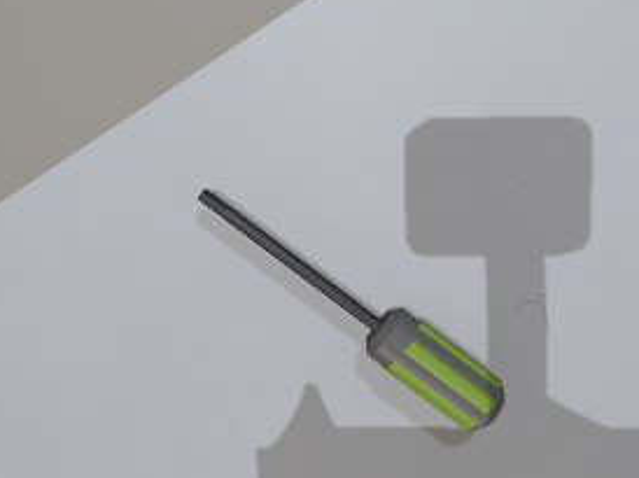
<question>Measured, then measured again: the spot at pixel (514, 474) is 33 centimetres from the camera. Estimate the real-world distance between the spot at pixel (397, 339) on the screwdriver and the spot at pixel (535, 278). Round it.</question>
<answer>7 centimetres</answer>
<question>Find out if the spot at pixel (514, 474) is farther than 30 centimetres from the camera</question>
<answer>Yes</answer>
